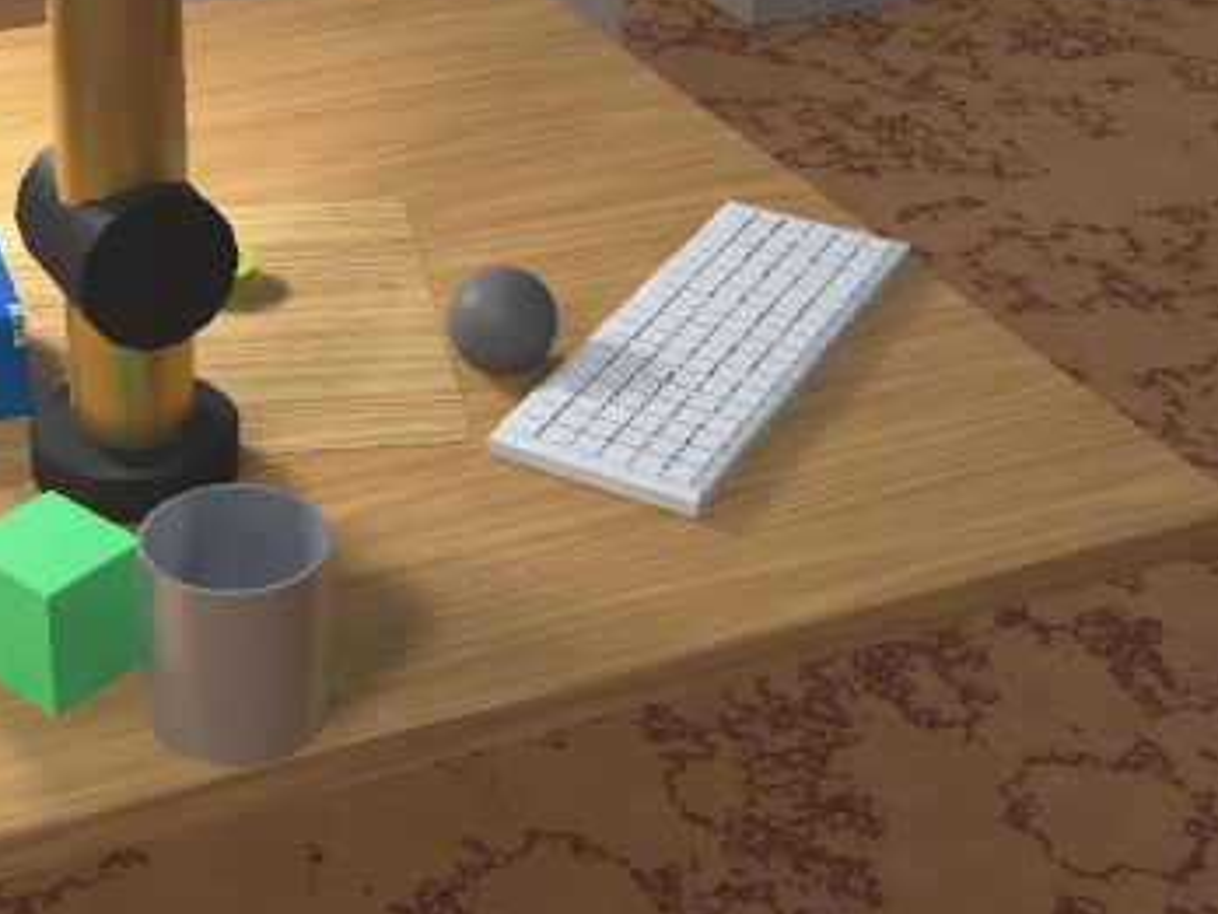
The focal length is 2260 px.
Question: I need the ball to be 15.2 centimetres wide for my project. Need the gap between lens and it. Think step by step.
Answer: Actual size ~ 6.2 cm
Endpoints: (449, 322), (554, 322)
Apparent size = 554 - 449 = 105 px
Depth = focal length * actual size / apparent size = 2260 * 6.2 / 105 = 133.4 cm
